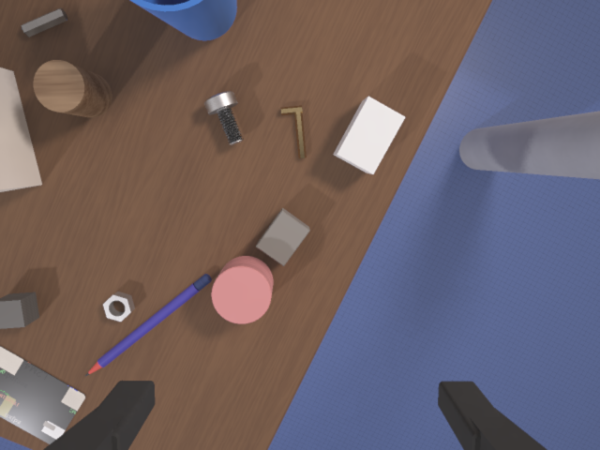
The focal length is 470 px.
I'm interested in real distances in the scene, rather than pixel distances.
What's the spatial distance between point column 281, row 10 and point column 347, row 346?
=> 881 mm
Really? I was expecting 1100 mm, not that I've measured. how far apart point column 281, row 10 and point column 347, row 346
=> 881 mm
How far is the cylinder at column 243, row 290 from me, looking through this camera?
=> 339 mm
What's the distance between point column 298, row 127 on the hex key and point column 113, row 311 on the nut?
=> 204 mm
